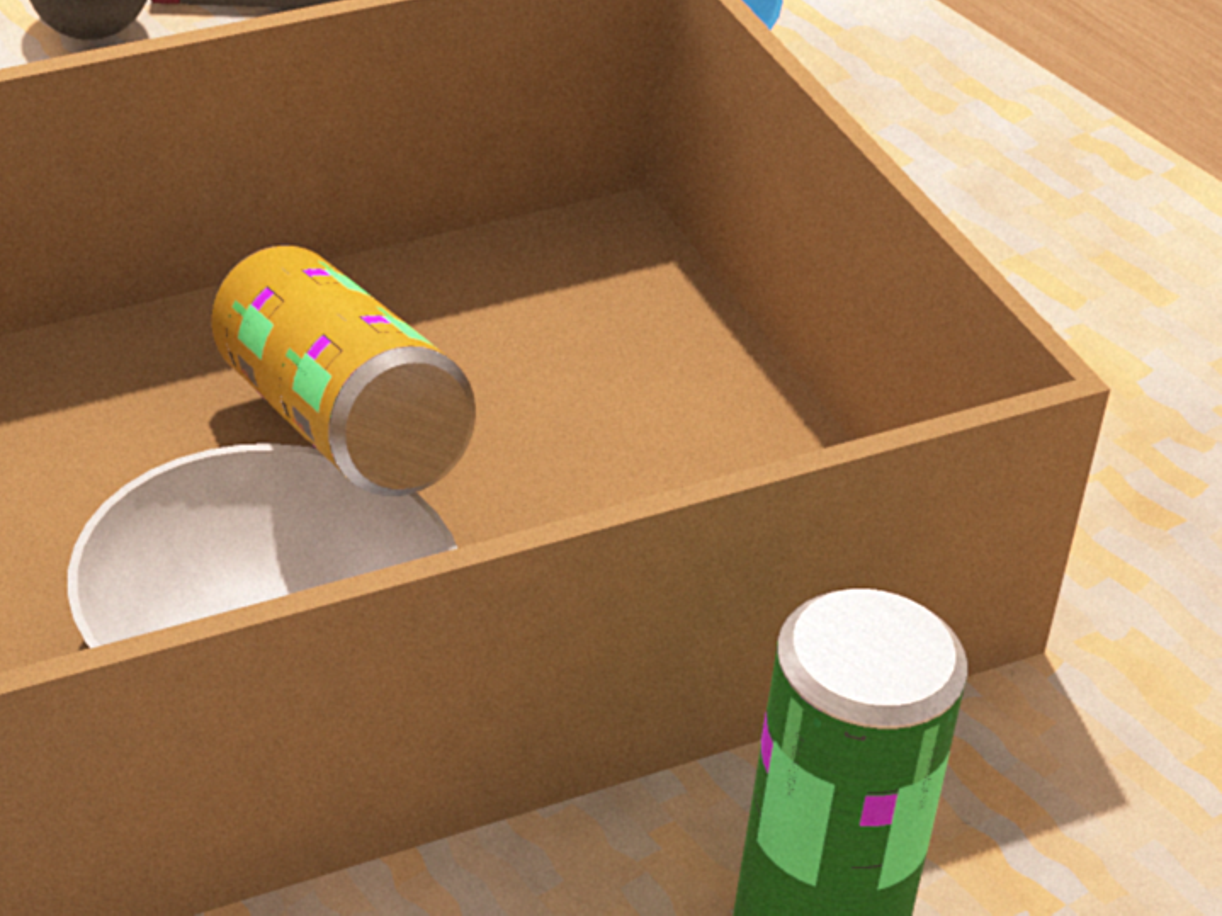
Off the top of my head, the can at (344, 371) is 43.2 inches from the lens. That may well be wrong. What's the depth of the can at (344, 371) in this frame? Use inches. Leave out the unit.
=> 36.6
